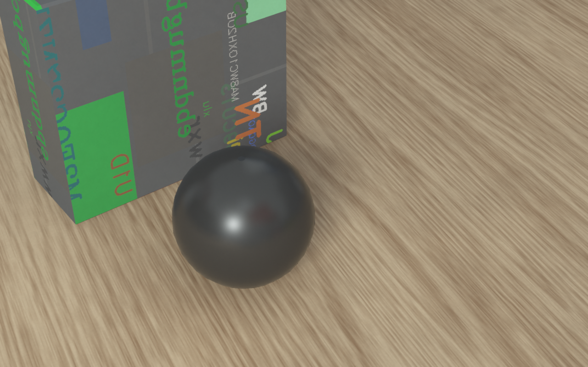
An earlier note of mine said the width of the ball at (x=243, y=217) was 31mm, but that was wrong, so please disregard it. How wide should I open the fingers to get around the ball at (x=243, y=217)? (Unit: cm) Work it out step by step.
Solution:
Depth ≈ 25.0 cm
Endpoints: (193, 166), (294, 267)
Size in the image = √((294 - 193)² + (267 - 166)²) = 143 px
Focal length ≈ 920 px
Real size = depth · size in the image / focal length = 25.0 · 143 / 920 = 3.9 cm
